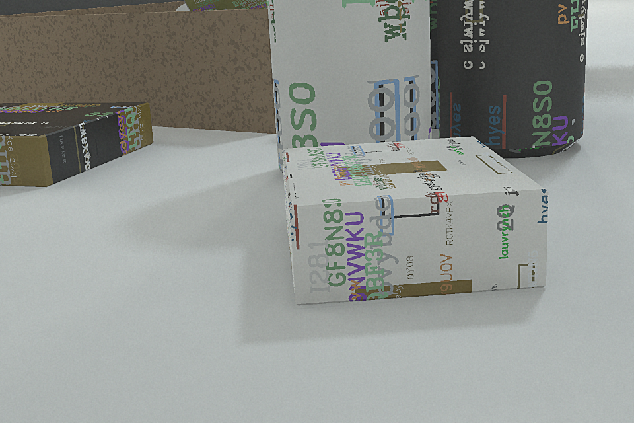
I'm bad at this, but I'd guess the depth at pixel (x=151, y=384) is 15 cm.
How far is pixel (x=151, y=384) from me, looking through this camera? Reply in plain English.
Pixel (x=151, y=384) sits about 19.6 cm away.
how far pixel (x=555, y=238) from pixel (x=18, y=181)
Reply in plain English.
Roughly 26 cm in a straight line.
